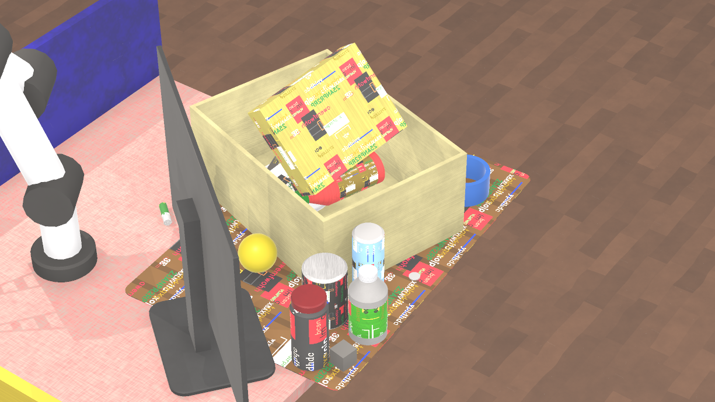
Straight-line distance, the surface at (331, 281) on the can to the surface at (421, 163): 0.37 m.
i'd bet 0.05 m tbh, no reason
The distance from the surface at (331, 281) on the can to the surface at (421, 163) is 0.37 m.
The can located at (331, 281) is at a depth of 2.51 m.
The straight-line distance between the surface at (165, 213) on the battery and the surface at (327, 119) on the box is 0.35 m.
